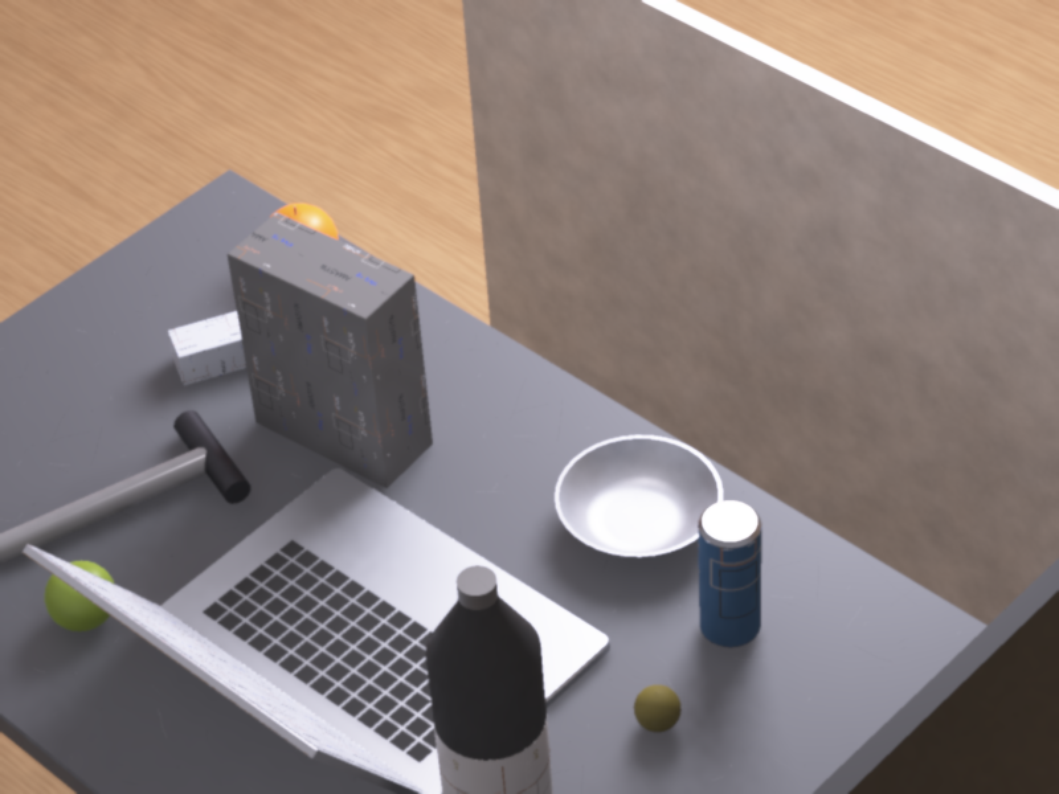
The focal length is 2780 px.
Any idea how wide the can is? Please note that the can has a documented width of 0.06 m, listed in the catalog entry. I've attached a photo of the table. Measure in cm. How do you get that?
Actual size = 6.0 cm (from the question)
There's nothing to calculate: the width is 6.0 cm.
